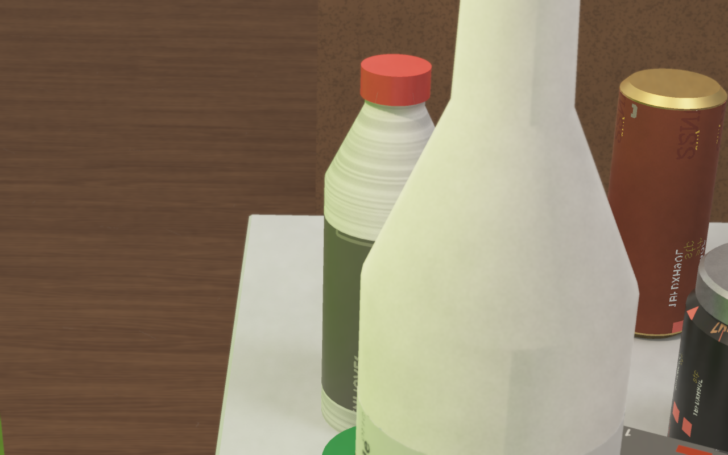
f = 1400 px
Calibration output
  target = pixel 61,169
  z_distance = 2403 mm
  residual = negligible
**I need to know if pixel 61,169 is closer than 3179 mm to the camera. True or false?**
True.

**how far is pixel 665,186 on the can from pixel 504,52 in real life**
334 mm

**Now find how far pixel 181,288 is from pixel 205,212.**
I get 264 mm.

